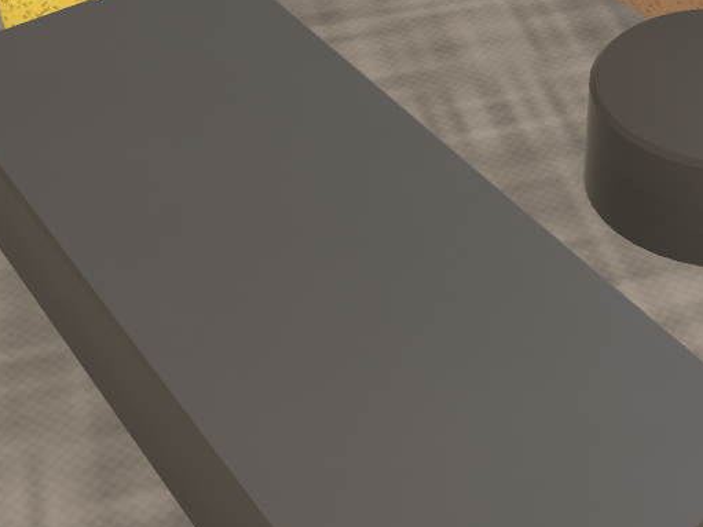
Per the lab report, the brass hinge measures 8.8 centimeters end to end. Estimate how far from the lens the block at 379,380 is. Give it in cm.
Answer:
17.3
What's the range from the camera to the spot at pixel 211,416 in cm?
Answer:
17.1
